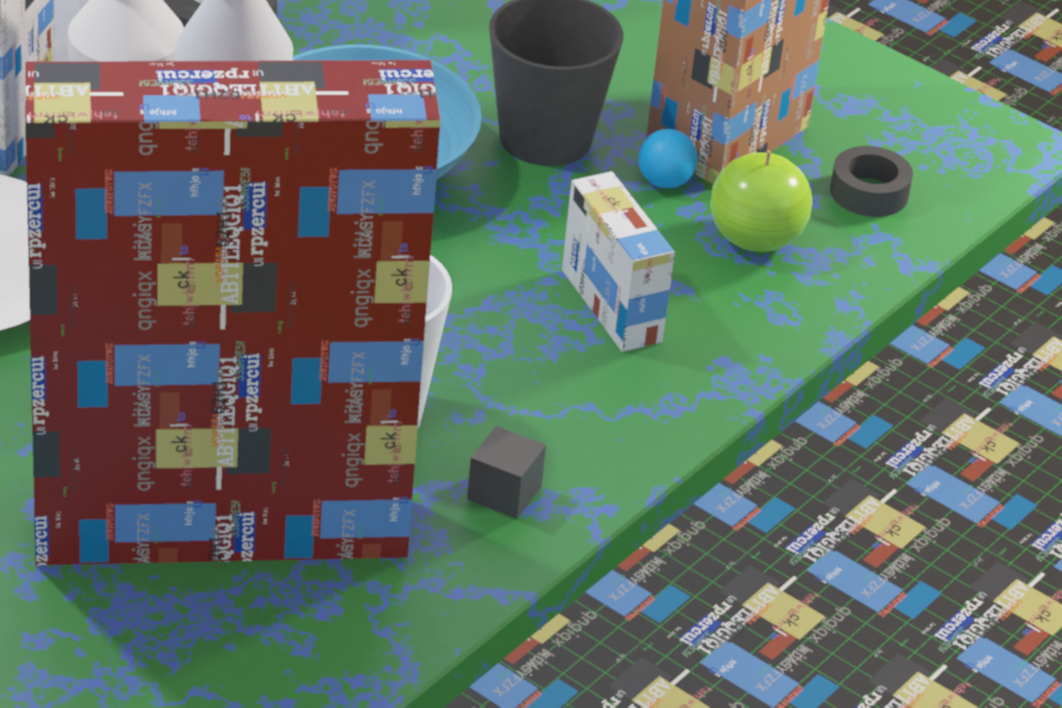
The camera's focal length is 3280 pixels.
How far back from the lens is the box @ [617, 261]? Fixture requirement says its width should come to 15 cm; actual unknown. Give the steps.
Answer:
Actual size ≈ 9.7 cm
Edge pixels: (570, 196), (664, 324)
Size in pixels = sqrt((664 - 570)^2 + (324 - 196)^2) = 159 px
Depth = focal length * actual size / size in pixels = 3280 * 9.7 / 159 = 200.1 cm
